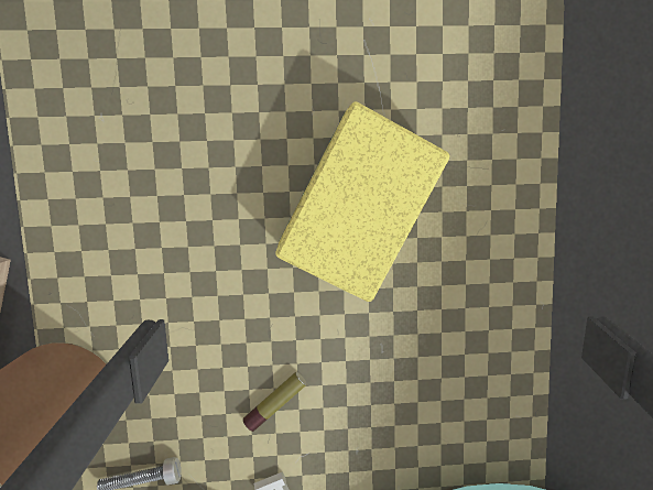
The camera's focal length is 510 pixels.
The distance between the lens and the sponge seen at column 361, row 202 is 0.264m.
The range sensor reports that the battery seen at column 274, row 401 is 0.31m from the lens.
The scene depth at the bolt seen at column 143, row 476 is 0.313m.
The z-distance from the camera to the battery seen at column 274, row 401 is 0.31m.
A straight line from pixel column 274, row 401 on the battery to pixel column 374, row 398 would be 0.063m long.
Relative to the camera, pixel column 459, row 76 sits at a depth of 0.296m.
